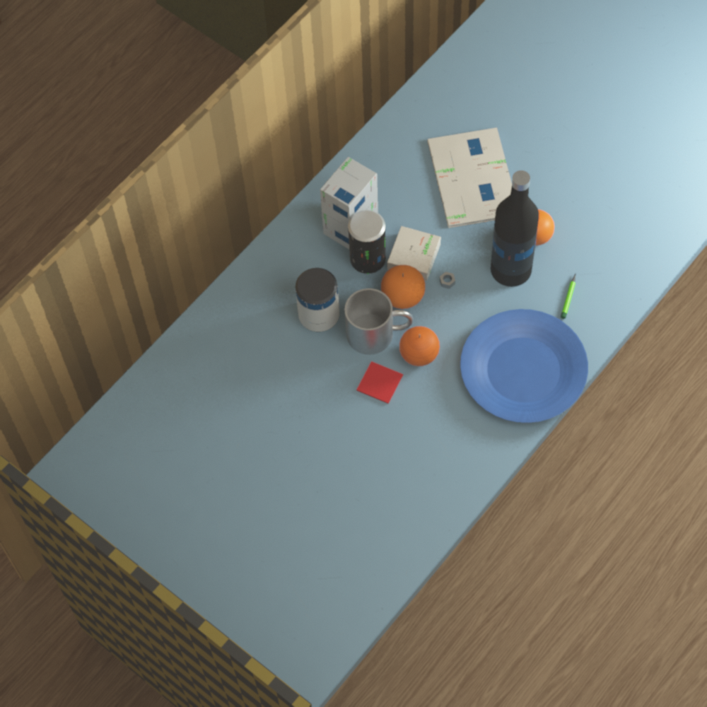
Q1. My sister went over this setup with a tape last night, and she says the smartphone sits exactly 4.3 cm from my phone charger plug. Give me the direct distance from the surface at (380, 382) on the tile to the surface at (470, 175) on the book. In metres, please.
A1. About 0.46 metres apart.

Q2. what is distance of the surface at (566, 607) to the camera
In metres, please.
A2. Somewhere near 3.59 metres.

